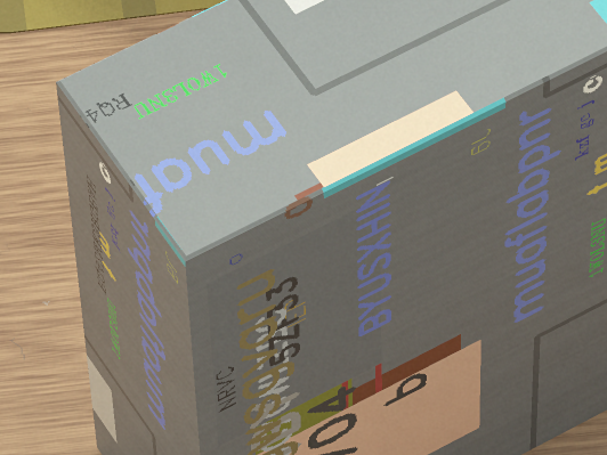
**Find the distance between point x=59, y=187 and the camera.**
118.4 centimetres

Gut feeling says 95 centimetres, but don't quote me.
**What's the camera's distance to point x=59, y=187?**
118.4 centimetres

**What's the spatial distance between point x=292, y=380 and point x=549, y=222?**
7.4 centimetres

